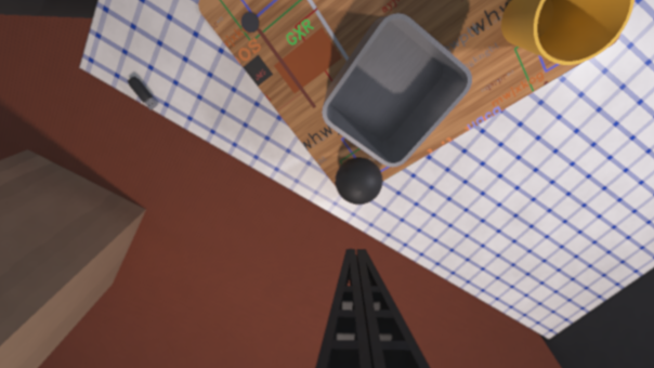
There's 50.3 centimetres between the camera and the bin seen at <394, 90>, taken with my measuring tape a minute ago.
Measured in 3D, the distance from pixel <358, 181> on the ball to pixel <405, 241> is 21.5 centimetres.
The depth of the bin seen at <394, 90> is 50.3 centimetres.
